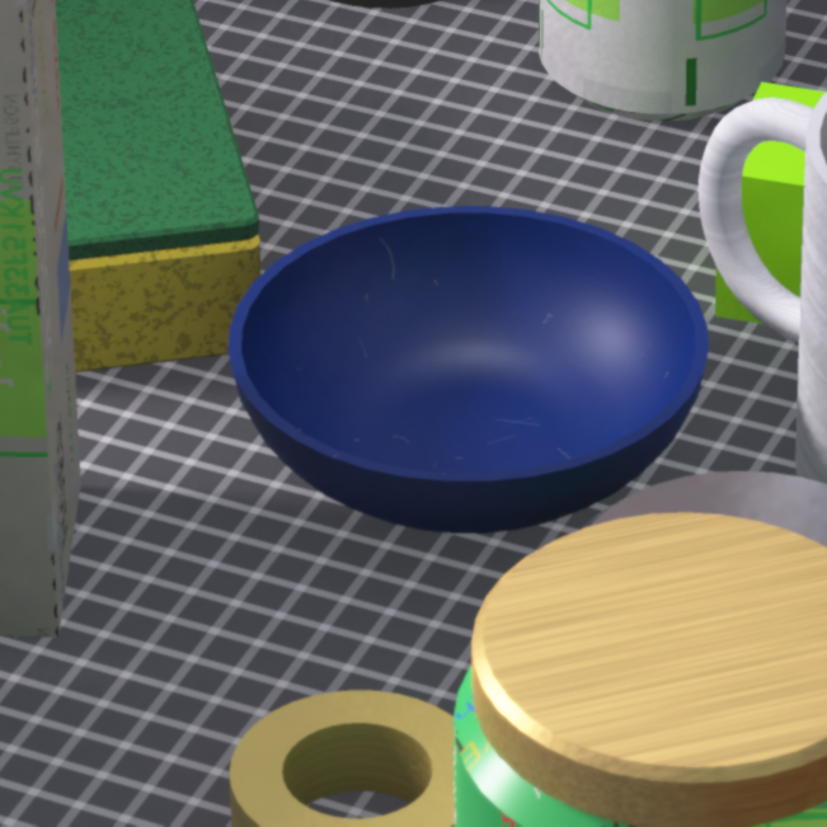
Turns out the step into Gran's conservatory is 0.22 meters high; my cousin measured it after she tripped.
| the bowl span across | 0.11 meters |
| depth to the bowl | 1.33 meters |
